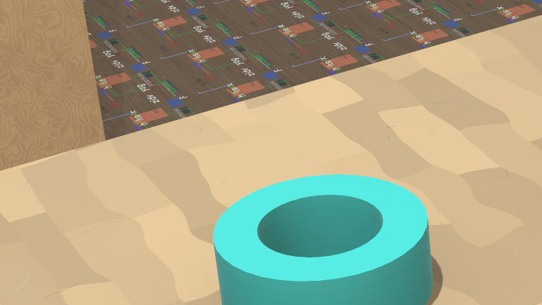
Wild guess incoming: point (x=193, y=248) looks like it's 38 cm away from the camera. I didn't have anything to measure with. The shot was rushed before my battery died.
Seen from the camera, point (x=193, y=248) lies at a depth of 50.9 cm.
